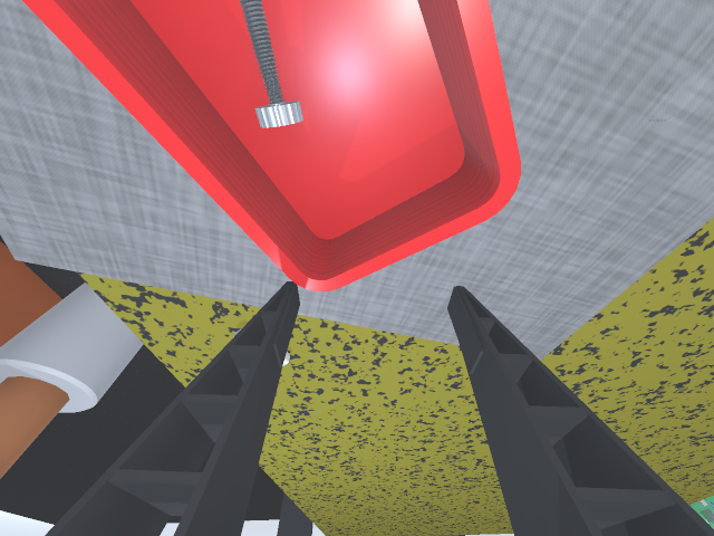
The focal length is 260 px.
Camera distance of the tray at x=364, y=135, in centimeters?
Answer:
about 12.7 cm
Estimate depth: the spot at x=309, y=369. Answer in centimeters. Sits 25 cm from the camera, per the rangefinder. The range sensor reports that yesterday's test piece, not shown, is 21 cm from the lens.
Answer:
25 cm
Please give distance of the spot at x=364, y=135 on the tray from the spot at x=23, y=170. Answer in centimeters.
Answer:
about 18.1 cm
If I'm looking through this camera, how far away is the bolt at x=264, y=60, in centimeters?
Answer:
about 9.9 cm
